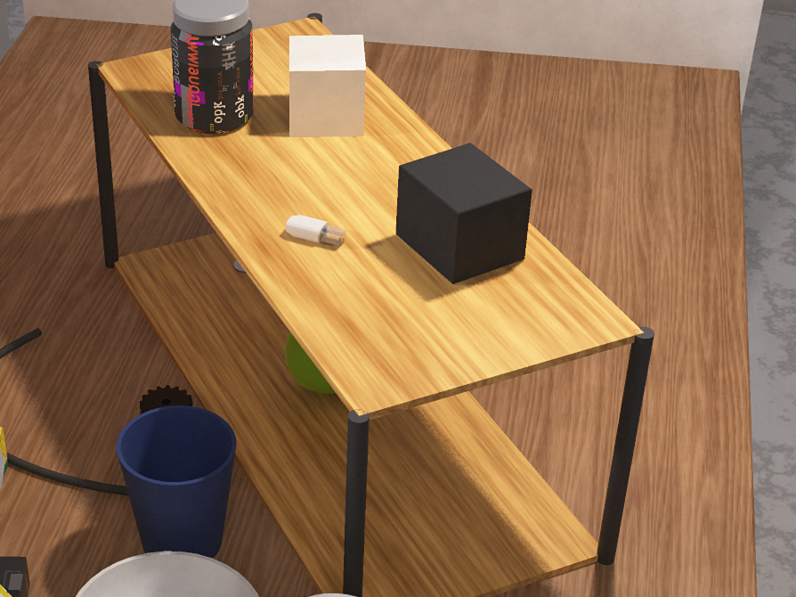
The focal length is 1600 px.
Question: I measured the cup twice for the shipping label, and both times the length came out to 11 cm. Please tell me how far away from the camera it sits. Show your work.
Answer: Actual size = 11.0 cm (as stated)
Endpoints: (168, 551), (179, 405)
Size in pixels = √((179 − 168)² + (551 − 405)²) = 146 px
Distance from the camera = focal length × actual size ÷ size in pixels = 1600 × 11.0 ÷ 146 = 120.5 cm
